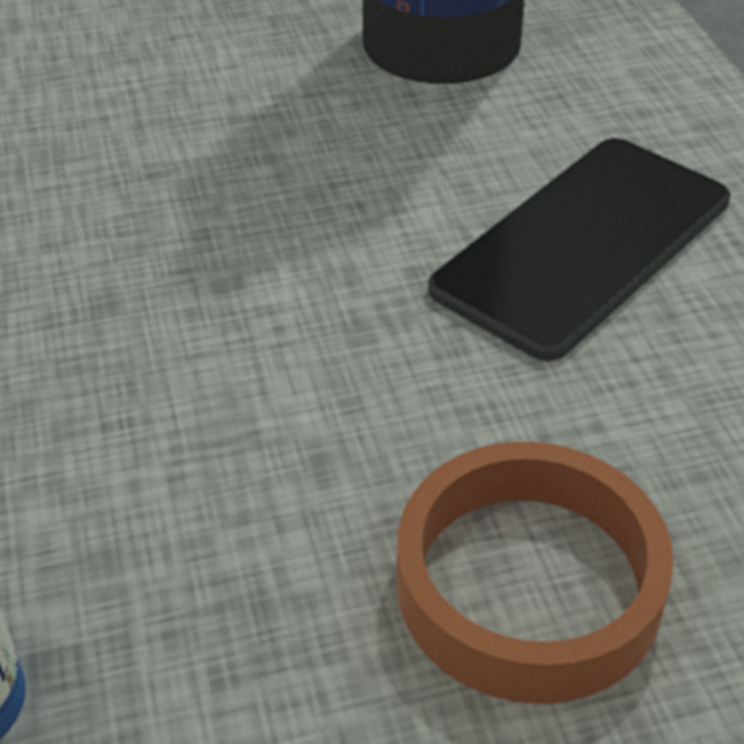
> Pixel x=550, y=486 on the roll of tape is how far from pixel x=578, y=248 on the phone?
roughly 14 centimeters
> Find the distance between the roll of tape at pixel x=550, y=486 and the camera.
roughly 46.4 centimeters
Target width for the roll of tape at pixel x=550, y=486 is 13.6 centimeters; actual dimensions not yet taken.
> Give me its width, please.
roughly 9 centimeters
